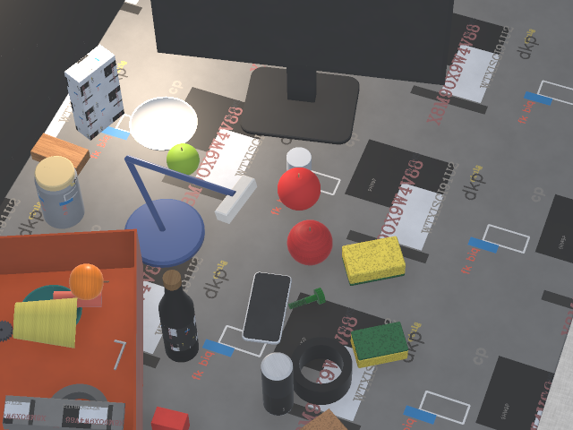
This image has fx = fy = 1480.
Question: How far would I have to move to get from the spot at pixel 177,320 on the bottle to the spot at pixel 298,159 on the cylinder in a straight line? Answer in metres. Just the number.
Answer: 0.48

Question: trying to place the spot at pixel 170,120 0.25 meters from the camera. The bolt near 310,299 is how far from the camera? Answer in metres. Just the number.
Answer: 2.66

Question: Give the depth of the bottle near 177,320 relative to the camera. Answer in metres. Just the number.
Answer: 2.5

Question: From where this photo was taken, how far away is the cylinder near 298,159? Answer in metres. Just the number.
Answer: 2.82

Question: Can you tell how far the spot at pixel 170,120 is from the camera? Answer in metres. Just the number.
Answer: 2.92

